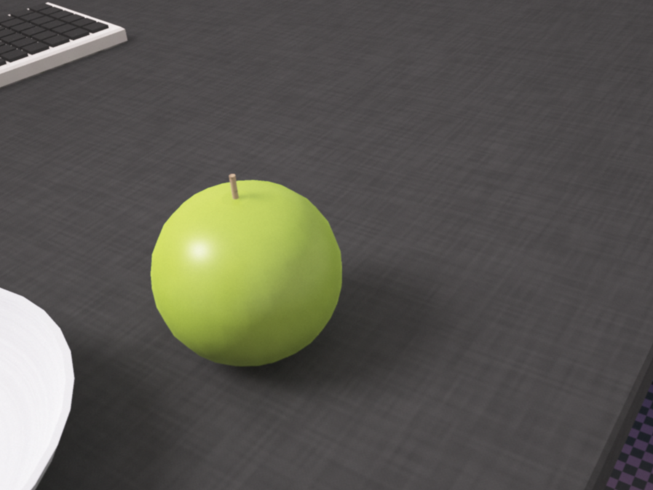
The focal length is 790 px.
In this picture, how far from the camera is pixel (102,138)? about 21 inches
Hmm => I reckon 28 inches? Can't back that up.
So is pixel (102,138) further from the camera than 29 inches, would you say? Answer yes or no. no
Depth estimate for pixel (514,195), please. about 17 inches
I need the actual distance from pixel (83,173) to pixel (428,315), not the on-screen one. about 10 inches
